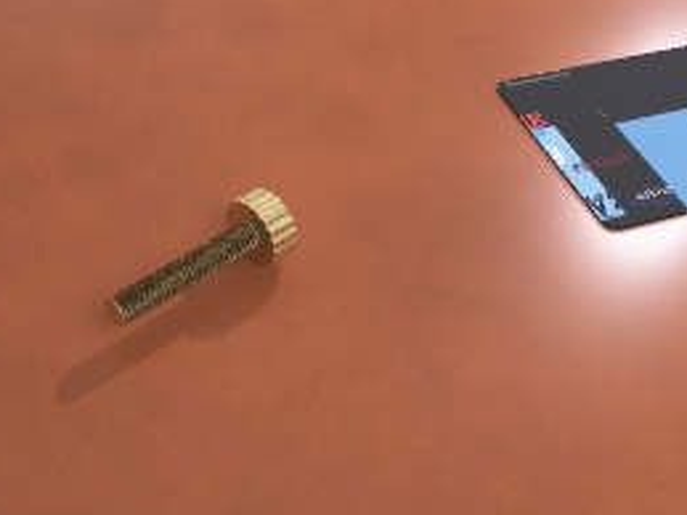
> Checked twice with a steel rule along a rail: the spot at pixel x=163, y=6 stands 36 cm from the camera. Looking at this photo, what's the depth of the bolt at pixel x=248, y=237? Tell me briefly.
27.7 cm.
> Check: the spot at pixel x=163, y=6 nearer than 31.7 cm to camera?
Nope
